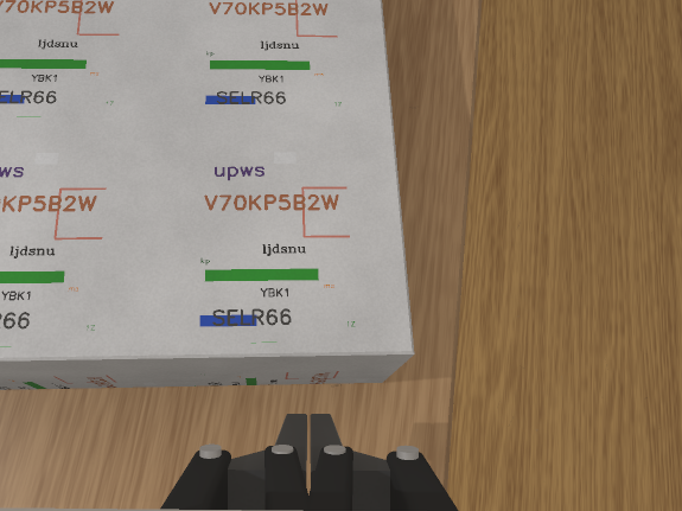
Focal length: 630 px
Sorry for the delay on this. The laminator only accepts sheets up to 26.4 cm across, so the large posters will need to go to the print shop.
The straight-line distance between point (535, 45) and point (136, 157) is 109 cm.
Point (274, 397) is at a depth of 22.4 cm.
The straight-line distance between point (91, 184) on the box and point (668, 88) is 118.2 cm.
